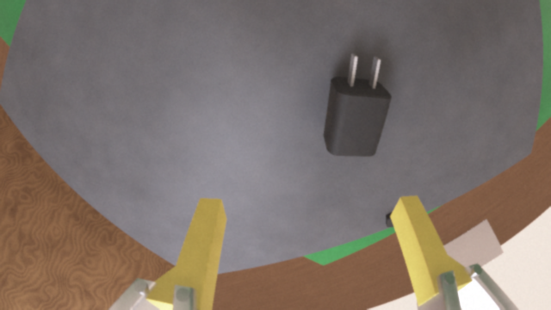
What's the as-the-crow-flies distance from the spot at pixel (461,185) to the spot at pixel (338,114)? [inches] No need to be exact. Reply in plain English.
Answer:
My estimate is 7 inches.
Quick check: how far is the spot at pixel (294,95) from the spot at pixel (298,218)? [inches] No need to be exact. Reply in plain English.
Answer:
Roughly 5 inches in a straight line.
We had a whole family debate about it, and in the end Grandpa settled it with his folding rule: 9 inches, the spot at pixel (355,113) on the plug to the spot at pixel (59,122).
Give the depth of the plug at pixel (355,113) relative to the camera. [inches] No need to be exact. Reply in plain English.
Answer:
4 inches from the camera.
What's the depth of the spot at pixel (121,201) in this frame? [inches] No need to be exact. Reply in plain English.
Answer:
Depth: 8 inches.
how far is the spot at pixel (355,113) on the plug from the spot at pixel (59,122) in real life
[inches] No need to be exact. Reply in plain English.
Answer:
I get 9 inches.
